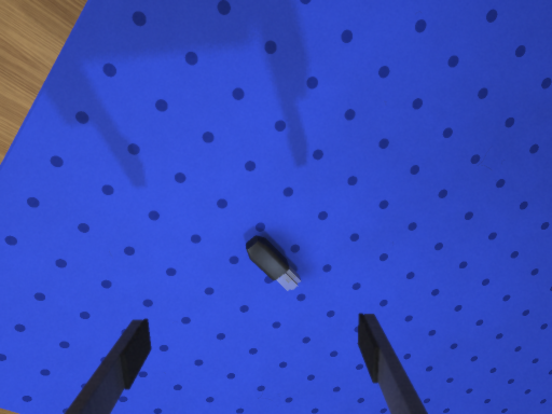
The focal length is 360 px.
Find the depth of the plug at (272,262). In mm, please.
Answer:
224
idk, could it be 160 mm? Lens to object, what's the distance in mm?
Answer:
224
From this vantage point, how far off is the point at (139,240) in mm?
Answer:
220
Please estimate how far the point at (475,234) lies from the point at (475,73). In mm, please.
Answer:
112
